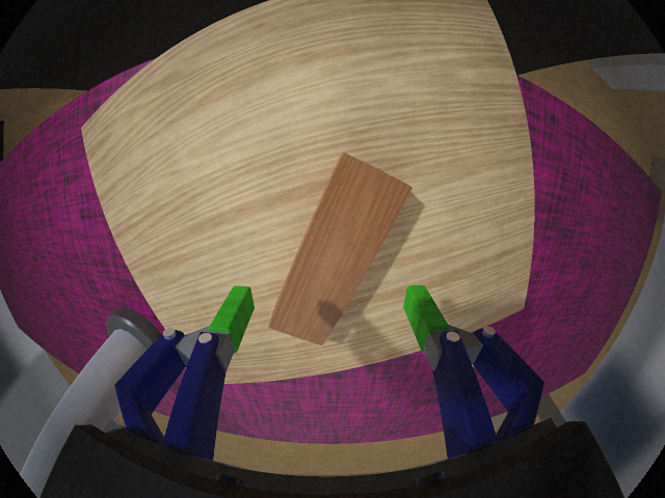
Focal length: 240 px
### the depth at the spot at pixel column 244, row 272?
17.6 centimeters

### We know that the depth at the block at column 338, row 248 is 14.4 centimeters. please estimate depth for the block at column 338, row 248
14.4 centimeters

